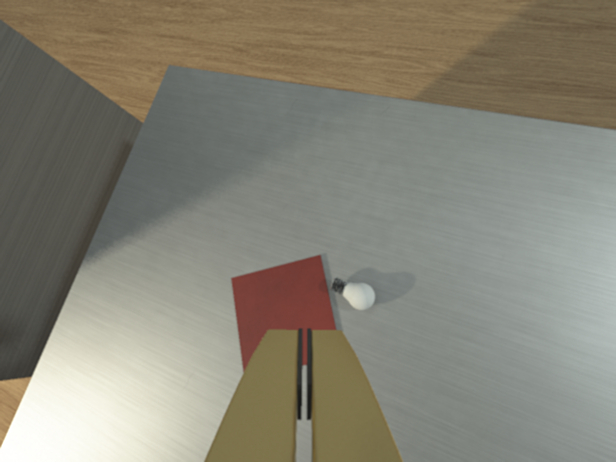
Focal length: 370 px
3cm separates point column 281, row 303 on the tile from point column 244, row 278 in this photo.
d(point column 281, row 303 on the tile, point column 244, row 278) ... 3cm
